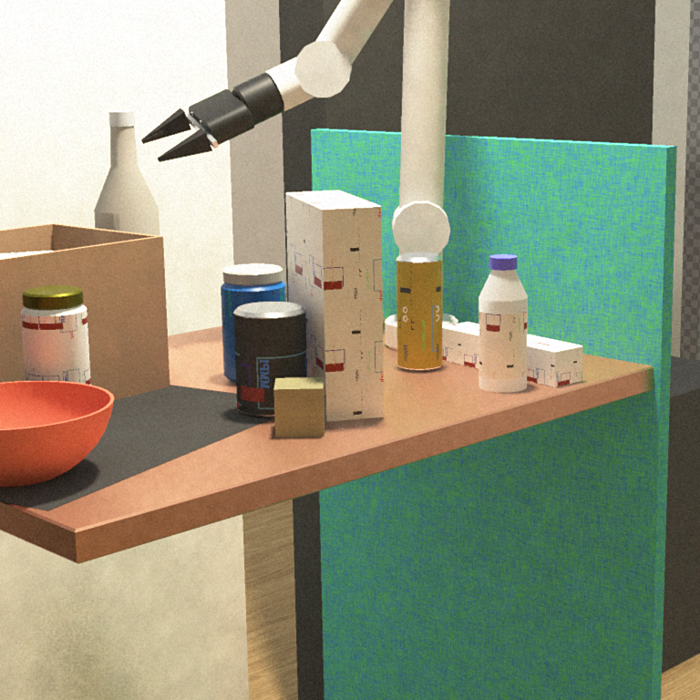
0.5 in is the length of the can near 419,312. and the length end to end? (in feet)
It looks closer to 0.5 ft, so I'd double-check that 0.5 in.
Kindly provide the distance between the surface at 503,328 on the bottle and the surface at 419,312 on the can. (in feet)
Around 0.4 ft
